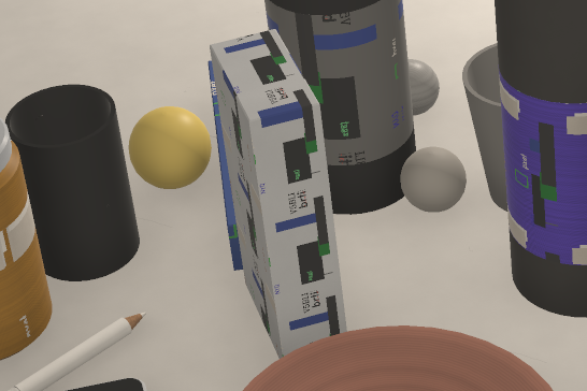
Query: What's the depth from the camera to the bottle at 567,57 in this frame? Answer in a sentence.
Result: Relative to the camera, the bottle at 567,57 sits at a depth of 1.07 m.
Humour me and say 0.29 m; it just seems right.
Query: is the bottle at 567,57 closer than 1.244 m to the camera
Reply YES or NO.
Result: YES
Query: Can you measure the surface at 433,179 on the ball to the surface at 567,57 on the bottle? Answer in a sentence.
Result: Taking depth into account, the surface at 433,179 on the ball and the surface at 567,57 on the bottle are 0.2 m apart.
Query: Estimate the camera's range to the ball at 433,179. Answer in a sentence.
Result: The camera sees the ball at 433,179 at a depth of 1.244 m.
